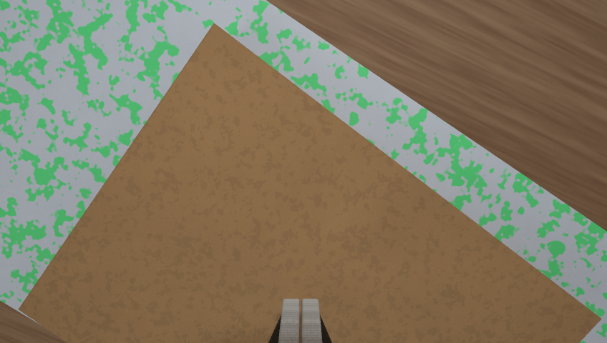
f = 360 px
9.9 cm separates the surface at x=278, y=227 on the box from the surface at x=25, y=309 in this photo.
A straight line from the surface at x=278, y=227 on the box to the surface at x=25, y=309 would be 9.9 cm long.
